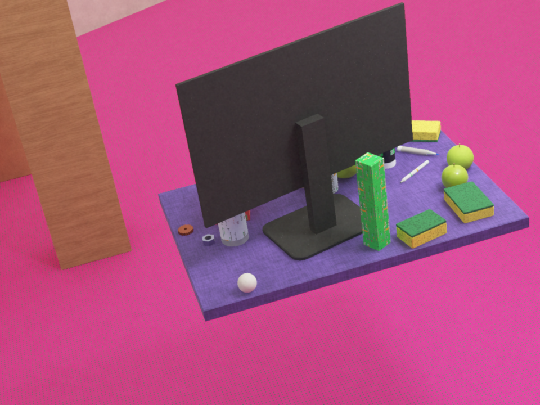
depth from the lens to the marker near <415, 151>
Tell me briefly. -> The depth of the marker near <415, 151> is 7.8 feet.
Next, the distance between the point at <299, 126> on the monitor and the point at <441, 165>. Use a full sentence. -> The point at <299, 126> on the monitor and the point at <441, 165> are 1.6 feet apart.
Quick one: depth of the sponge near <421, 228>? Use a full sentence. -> Relative to the camera, the sponge near <421, 228> sits at a depth of 6.7 feet.
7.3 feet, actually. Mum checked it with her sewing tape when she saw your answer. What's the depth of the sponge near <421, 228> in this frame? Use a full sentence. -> In camera coordinates, the sponge near <421, 228> has a depth of 7.3 feet.
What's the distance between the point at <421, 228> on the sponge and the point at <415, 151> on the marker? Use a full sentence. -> Taking depth into account, the point at <421, 228> on the sponge and the point at <415, 151> on the marker are 1.3 feet apart.
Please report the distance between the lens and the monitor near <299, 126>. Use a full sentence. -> In camera coordinates, the monitor near <299, 126> has a depth of 7.1 feet.
